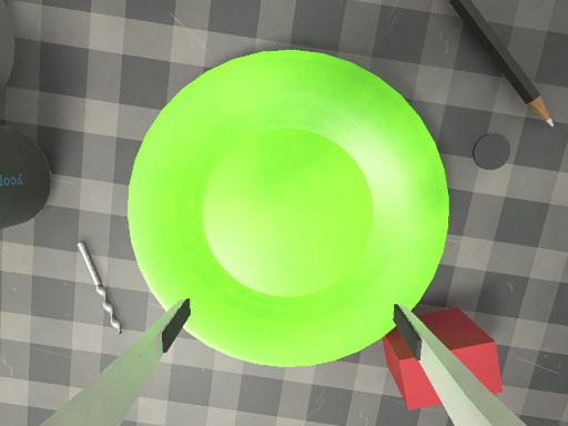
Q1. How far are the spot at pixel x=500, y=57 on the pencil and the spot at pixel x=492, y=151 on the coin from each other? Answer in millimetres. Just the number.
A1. 56

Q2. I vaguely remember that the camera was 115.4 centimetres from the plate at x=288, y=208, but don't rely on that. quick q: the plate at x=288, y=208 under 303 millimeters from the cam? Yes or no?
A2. Yes.

